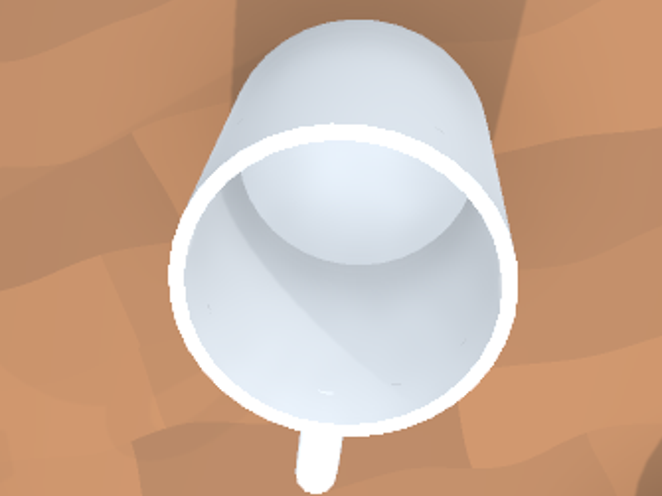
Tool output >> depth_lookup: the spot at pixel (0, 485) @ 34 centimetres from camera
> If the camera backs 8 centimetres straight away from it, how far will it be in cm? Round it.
42 centimetres
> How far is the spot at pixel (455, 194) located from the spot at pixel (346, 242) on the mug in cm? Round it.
About 3 centimetres
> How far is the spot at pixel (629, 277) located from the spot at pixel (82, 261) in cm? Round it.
About 15 centimetres
